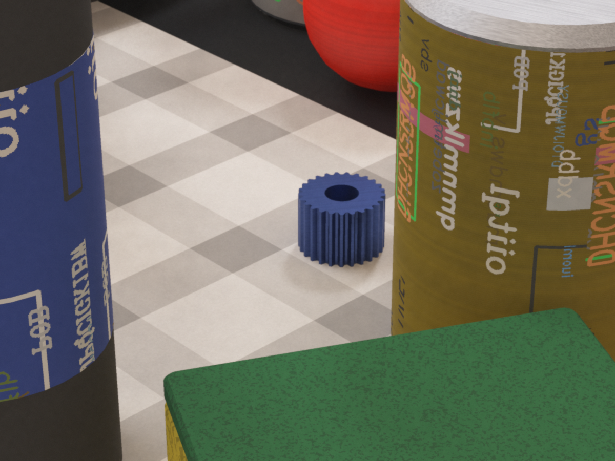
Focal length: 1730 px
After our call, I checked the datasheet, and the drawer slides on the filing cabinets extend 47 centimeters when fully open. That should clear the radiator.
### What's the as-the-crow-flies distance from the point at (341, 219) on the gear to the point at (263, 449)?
About 14 centimeters.

